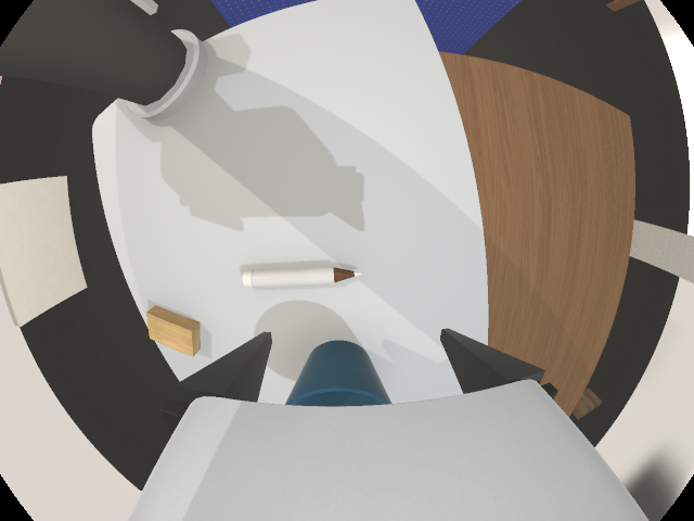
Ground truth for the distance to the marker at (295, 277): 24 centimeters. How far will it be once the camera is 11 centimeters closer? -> It works out to 13 centimeters.
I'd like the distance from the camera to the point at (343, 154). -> It's 23 centimeters away.
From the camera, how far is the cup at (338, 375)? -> The depth is 21 centimeters.
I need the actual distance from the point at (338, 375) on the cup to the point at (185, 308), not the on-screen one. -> I get 21 centimeters.
